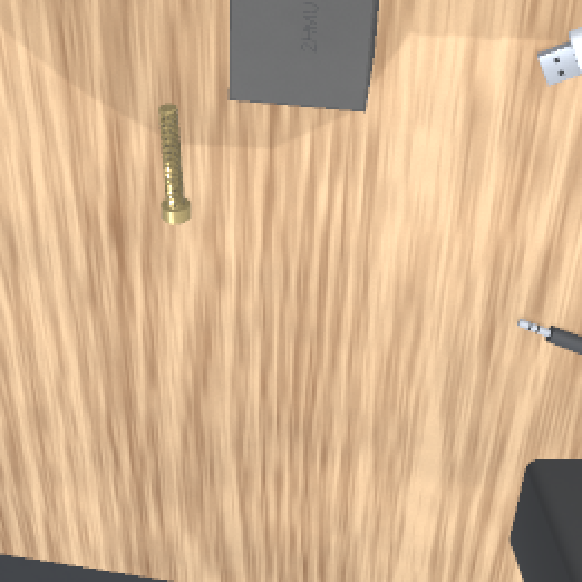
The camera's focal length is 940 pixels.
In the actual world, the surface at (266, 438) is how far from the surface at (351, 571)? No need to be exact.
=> 10 cm
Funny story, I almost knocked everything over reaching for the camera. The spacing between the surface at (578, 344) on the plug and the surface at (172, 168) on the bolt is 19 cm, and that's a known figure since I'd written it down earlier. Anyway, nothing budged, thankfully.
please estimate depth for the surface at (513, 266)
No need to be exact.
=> 41 cm
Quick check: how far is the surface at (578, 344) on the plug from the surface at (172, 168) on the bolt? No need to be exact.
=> 19 cm
